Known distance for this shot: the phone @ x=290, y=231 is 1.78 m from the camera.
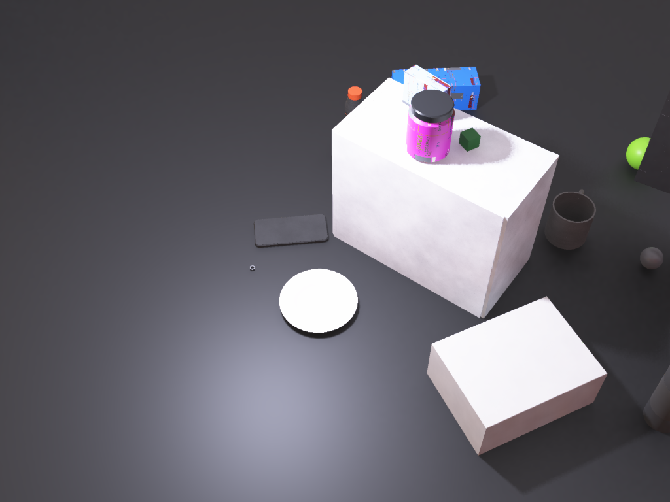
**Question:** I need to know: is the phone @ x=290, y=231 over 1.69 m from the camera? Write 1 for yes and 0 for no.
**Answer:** 1

